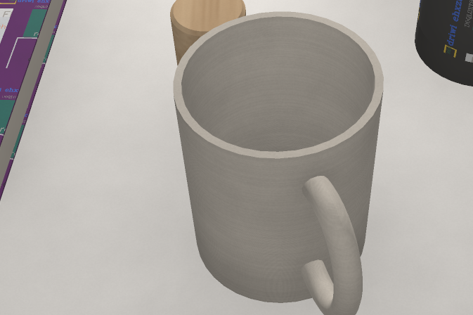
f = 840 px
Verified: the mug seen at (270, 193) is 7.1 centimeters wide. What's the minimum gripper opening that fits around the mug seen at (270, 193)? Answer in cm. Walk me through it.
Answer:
Physical size = 7.1 cm (your figure)
There's nothing to calculate: the width is 7.1 cm.
